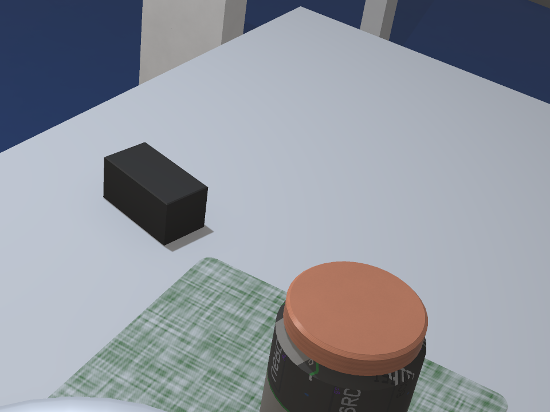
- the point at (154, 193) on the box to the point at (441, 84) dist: 0.413 metres
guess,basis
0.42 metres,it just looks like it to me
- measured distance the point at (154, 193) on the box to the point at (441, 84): 0.413 metres
